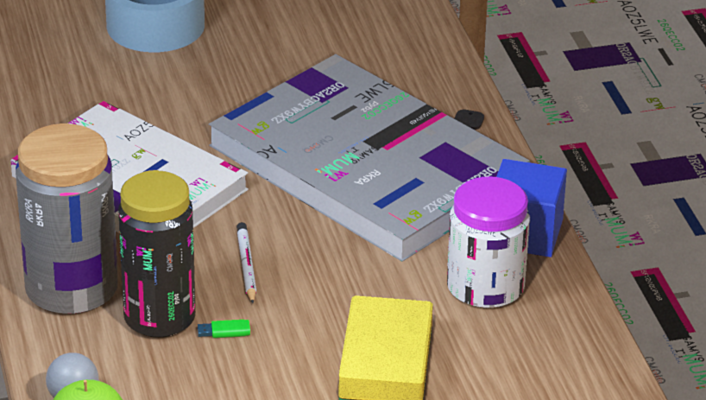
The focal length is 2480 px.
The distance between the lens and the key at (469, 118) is 2.35 meters.
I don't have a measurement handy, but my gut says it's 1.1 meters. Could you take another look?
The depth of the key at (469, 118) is 2.35 meters.
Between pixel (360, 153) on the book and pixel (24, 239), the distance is 0.35 meters.
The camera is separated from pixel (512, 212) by 2.08 meters.
